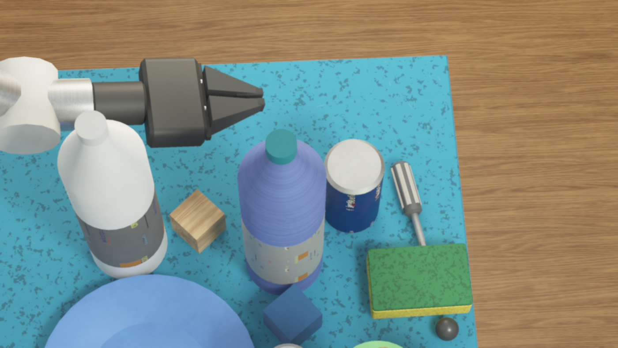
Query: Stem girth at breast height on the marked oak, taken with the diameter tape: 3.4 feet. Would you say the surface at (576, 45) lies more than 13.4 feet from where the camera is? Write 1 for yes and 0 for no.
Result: 0
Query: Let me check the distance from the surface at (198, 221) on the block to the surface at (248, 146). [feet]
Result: 0.4 feet
